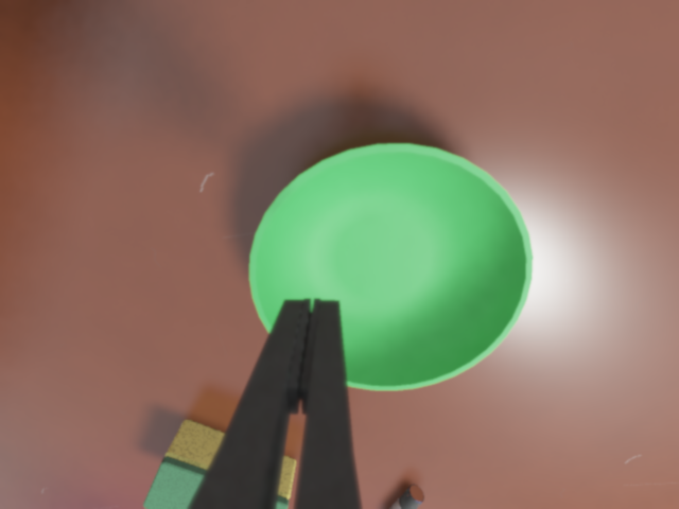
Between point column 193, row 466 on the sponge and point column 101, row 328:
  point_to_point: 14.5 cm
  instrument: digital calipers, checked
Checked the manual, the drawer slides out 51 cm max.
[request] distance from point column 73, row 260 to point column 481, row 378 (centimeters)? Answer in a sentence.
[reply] The 3D distance between point column 73, row 260 and point column 481, row 378 comes to 34.3 cm.
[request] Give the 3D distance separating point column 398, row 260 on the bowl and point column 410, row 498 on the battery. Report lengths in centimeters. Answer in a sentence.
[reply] Point column 398, row 260 on the bowl and point column 410, row 498 on the battery are 26.7 cm apart.
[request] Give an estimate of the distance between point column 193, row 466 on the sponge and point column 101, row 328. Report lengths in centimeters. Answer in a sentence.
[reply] A string stretched from point column 193, row 466 on the sponge to point column 101, row 328 would measure 14.5 cm.
